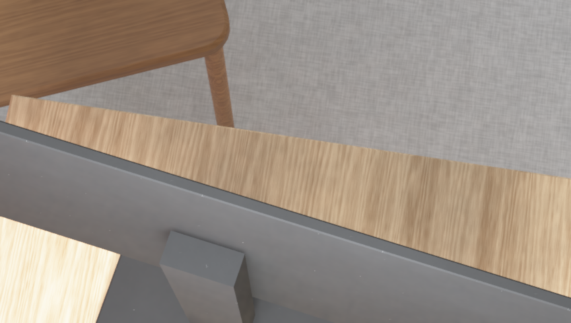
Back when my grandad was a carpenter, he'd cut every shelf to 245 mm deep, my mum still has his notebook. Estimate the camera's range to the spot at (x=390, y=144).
2063 mm

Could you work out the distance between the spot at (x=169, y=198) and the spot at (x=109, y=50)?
883 mm

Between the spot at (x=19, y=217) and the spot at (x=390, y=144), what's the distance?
1120 mm

